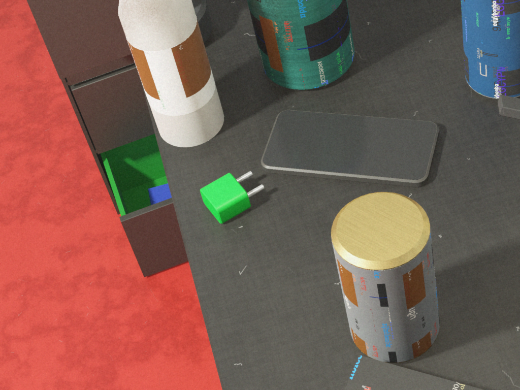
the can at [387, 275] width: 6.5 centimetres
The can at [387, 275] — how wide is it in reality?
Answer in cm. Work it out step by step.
Actual size = 6.5 cm (given)
No estimate is needed, so the answer is 6.5 cm.
